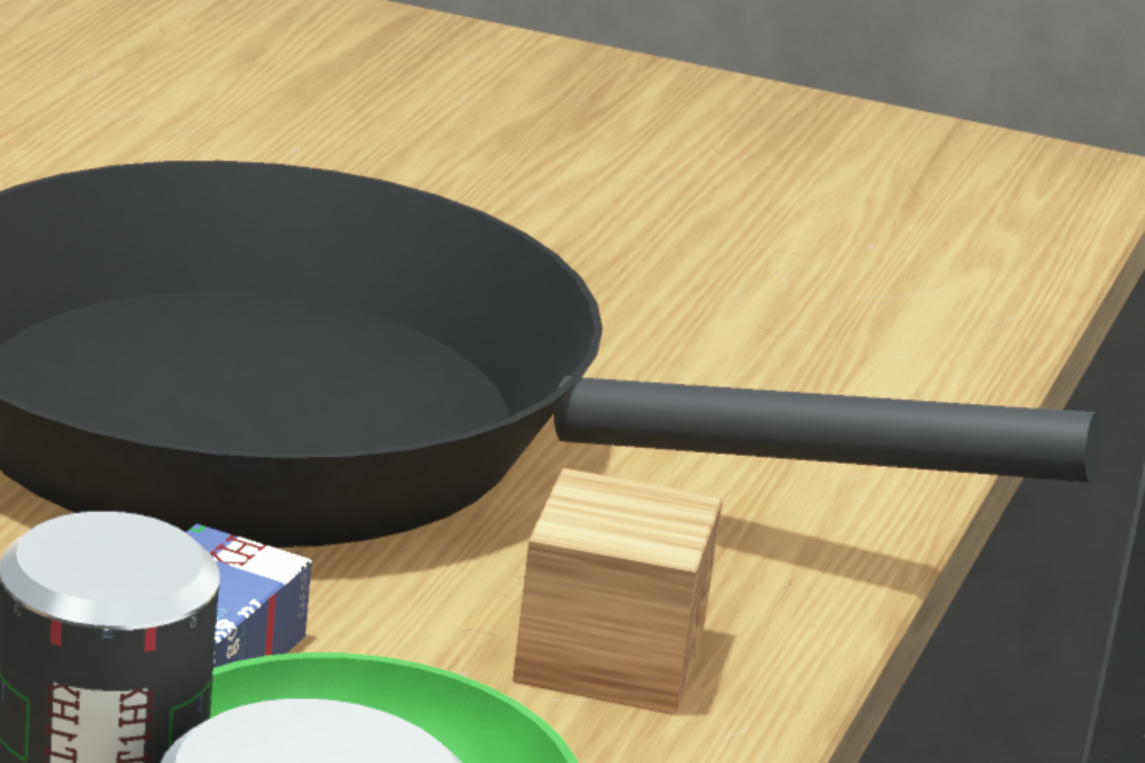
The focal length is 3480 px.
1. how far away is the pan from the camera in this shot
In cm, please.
124 centimeters
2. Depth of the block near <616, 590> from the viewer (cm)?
103 centimeters
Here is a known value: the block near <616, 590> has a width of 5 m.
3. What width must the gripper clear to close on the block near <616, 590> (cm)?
It looks closer to 5 centimeters, so I'd double-check that 5 m.
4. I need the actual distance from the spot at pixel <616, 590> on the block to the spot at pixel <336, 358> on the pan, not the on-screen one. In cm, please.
24 centimeters
